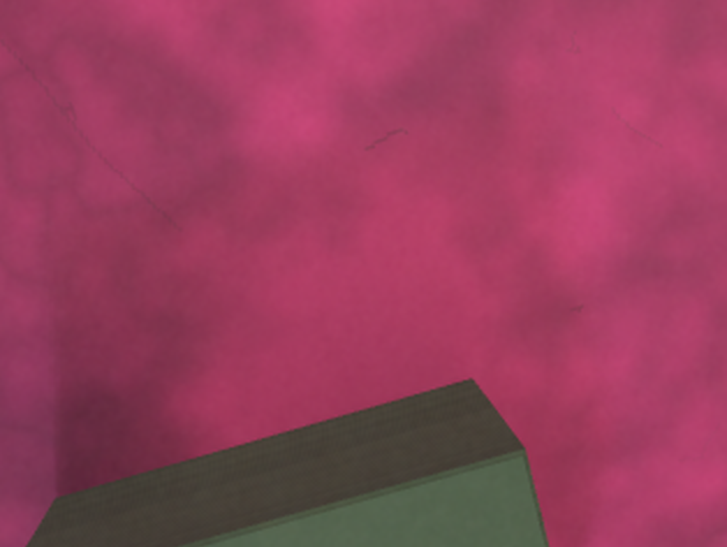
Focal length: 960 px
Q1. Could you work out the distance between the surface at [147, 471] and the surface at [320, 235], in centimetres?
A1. Roughly 4.7 cm

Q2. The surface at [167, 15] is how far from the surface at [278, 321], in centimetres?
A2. Roughly 4.7 cm

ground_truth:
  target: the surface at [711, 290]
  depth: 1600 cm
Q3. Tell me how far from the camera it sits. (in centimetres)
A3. I think there's been a mix-up: it looks like 15.4 cm, not 1600 cm.

